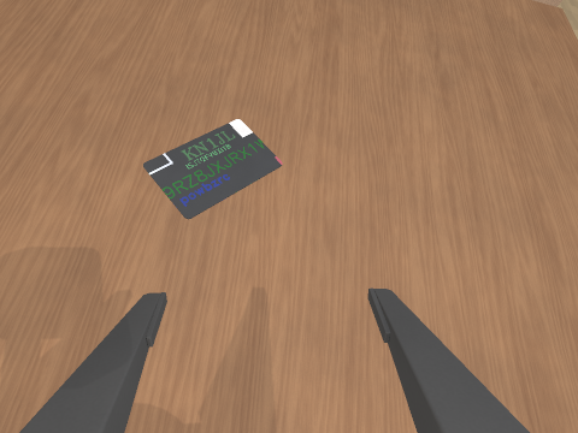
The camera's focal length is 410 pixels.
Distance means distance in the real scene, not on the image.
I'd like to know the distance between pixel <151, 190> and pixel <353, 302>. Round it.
about 0.15 meters
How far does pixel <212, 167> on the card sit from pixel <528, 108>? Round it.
about 0.32 meters
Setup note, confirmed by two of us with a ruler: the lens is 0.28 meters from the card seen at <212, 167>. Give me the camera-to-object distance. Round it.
0.28 meters
